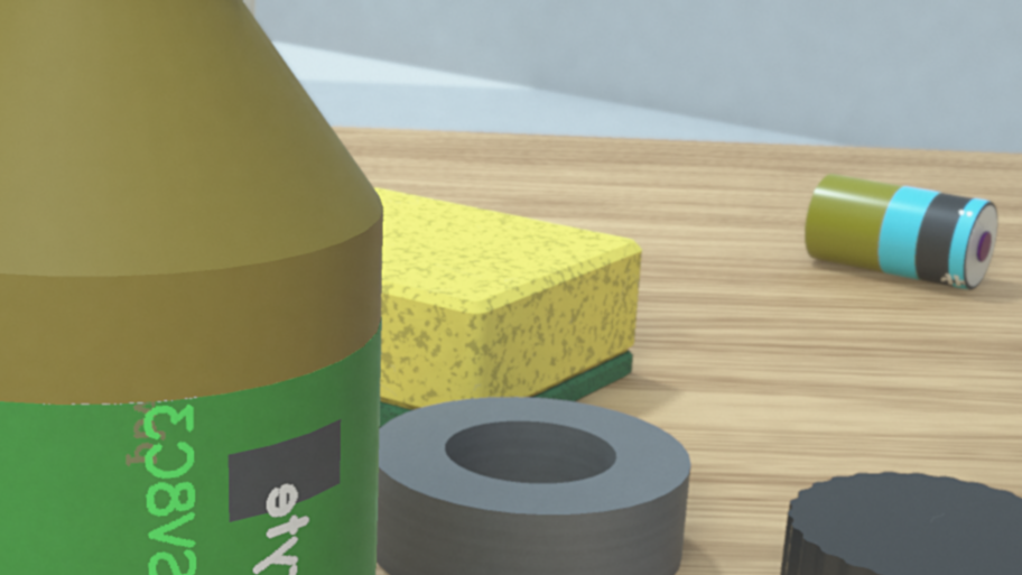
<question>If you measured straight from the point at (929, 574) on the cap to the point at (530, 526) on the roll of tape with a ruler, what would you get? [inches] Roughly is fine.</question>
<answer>Roughly 3 inches</answer>
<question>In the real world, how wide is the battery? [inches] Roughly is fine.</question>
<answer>Roughly 1 inch</answer>
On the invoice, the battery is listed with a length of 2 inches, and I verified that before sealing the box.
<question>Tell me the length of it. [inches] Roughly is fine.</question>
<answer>2 inches</answer>
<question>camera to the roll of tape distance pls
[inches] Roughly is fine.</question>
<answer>Roughly 11 inches</answer>
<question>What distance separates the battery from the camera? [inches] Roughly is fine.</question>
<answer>Roughly 19 inches</answer>
